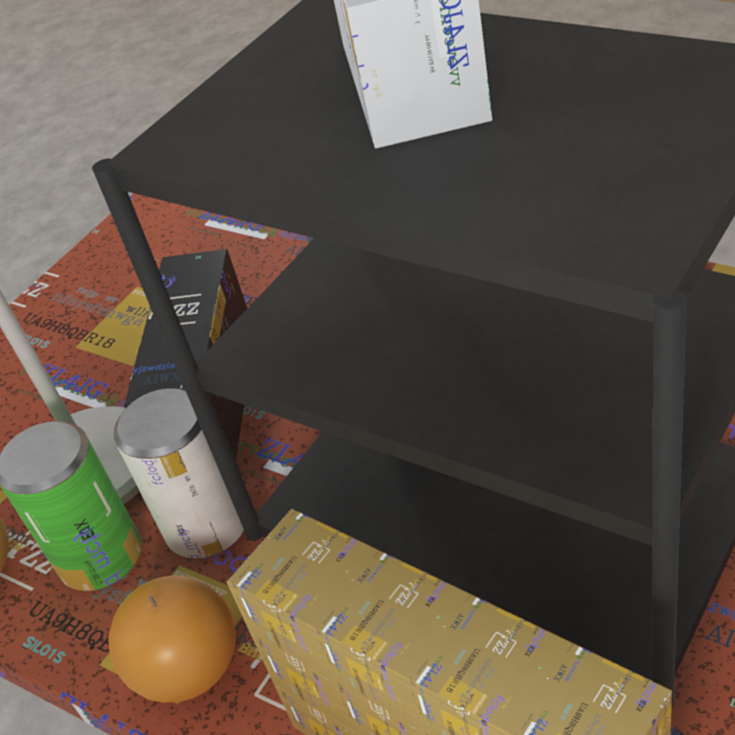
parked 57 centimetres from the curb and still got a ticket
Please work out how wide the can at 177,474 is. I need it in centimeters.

Roughly 5.7 centimetres.

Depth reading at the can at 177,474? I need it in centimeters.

Roughly 75.1 centimetres.

